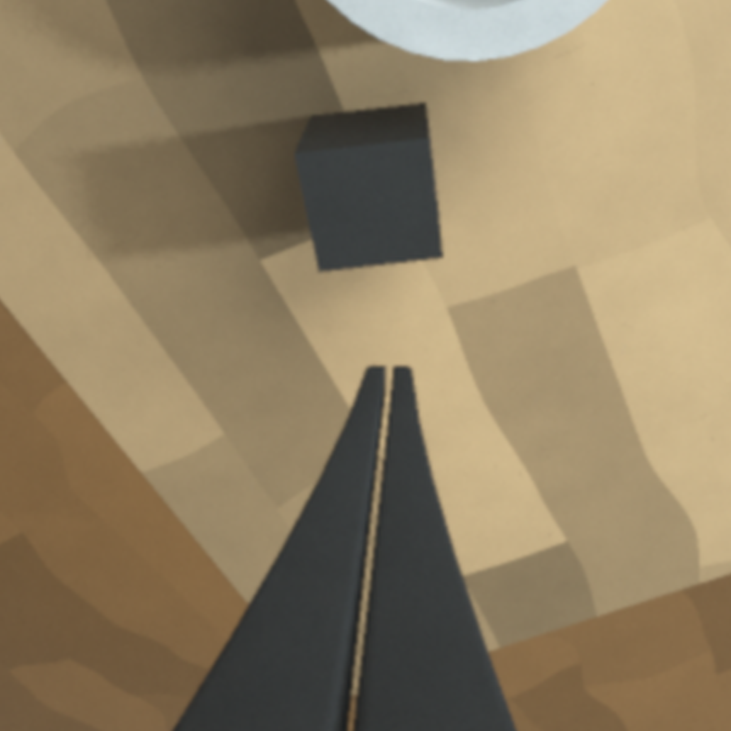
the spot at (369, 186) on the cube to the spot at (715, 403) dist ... 0.189 m
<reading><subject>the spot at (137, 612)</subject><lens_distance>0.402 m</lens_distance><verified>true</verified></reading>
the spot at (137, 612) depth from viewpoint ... 0.402 m
